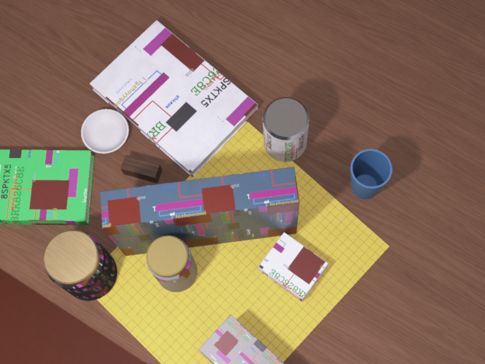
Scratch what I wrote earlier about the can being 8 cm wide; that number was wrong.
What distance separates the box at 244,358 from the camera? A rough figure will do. approximately 117 cm
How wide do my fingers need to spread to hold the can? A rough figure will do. approximately 7 cm
